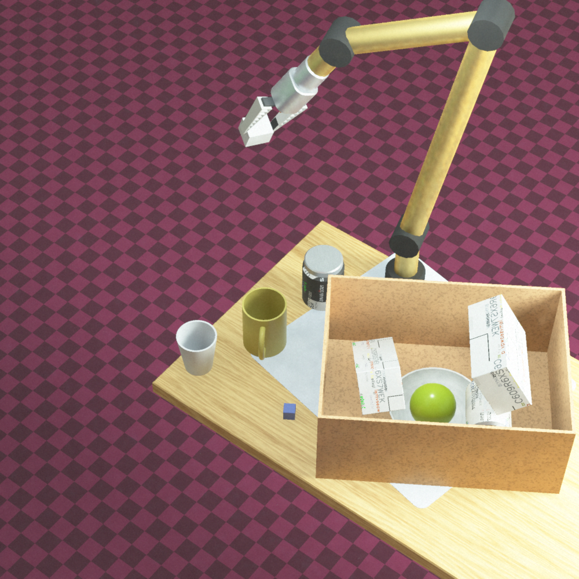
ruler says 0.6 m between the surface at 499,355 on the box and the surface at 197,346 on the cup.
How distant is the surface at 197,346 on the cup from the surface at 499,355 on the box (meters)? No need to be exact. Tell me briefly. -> 0.6 m
